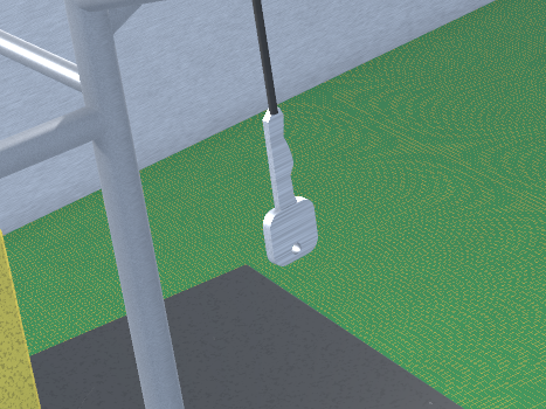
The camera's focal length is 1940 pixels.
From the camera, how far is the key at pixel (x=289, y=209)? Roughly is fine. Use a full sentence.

The distance from the camera to the key at pixel (x=289, y=209) is 0.62 meters.

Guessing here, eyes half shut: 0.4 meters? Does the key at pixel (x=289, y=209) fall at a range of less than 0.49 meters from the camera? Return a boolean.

False

